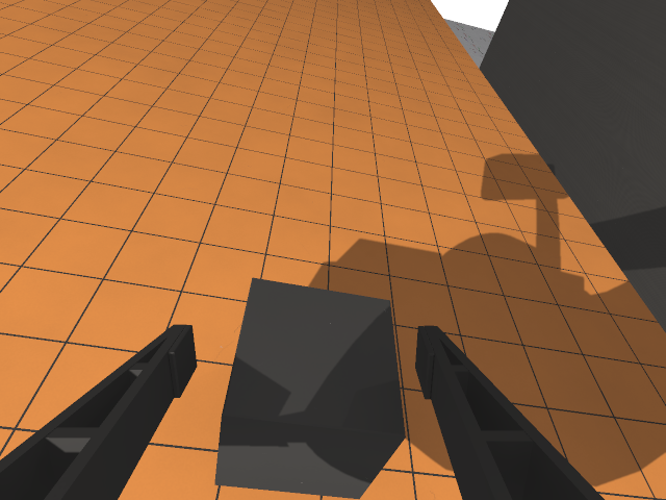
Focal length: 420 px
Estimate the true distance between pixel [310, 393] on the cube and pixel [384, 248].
about 15.4 cm
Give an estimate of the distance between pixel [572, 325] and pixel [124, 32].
about 48 cm
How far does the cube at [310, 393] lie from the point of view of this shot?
about 12.5 cm
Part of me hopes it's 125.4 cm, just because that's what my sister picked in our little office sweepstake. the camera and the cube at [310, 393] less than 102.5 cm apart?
yes
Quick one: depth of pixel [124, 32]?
about 43.3 cm
